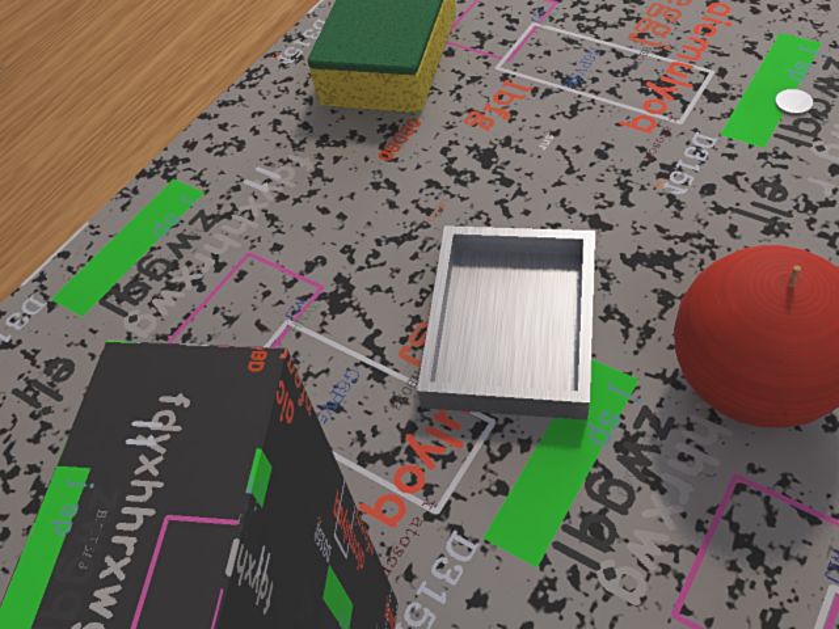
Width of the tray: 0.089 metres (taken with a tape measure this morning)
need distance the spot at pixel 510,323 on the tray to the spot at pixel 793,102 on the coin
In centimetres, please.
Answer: ~25.9 cm
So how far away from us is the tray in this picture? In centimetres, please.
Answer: ~47.5 cm
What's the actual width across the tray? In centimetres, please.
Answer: 8.9 cm
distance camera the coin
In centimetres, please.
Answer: ~55.5 cm
